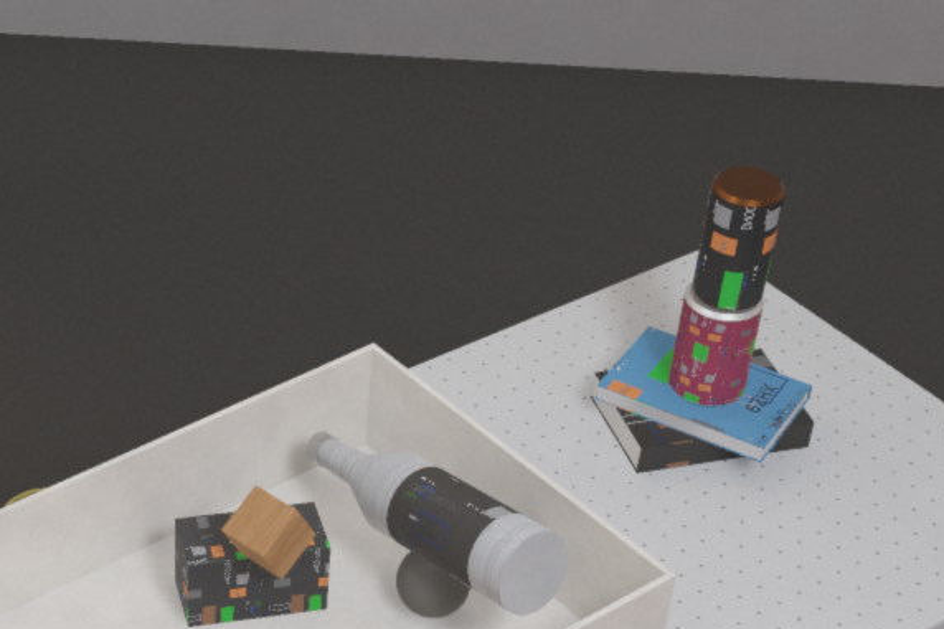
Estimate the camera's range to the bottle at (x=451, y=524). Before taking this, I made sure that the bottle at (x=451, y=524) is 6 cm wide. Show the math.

Actual size = 6.0 cm (your figure)
Edge pixels: (413, 551), (455, 478)
Size in the image = sqrt((455 - 413)^2 + (551 - 478)^2) = 84 px
Focal length ≈ 2180 px
Distance = focal length * actual size / size in the image = 2180 * 6.0 / 84 = 155.7 cm
